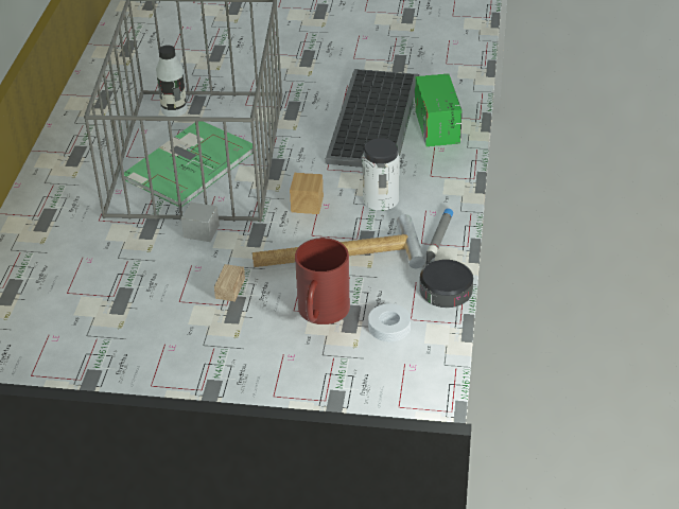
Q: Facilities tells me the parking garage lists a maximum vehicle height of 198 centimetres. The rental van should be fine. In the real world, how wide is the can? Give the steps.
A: Distance ≈ 204.7 cm
Edge pixels: (420, 283), (472, 283)
Apparent size = 472 - 420 = 52 px
Focal length ≈ 1300 px
Physical size = distance * apparent size / focal length = 204.7 * 52 / 1300 = 8.2 cm
